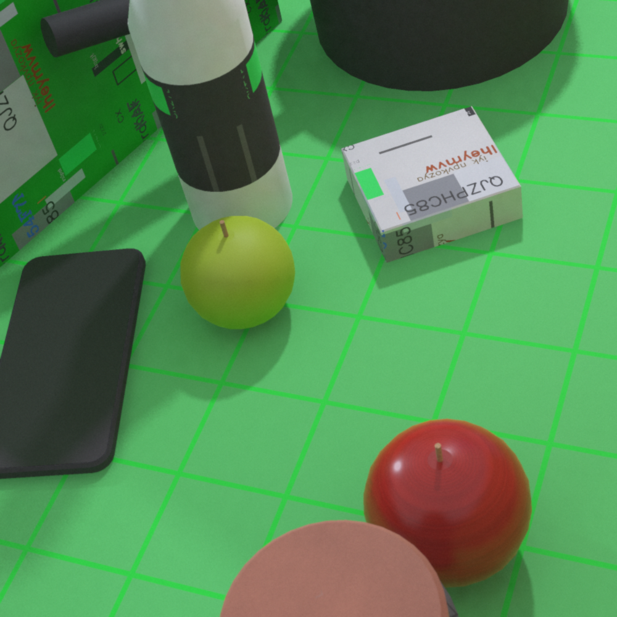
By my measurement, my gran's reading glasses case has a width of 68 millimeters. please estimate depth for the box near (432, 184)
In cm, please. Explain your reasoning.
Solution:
True span: about 8.3 cm
Opposite edges: (360, 206), (504, 159)
Span in pixels = sqrt((504 - 360)^2 + (206 - 159)^2) = 151 px
Focal length: about 1260 px
Distance = focal length * true span / span in pixels = 1260 * 8.3 / 151 = 69.3 cm
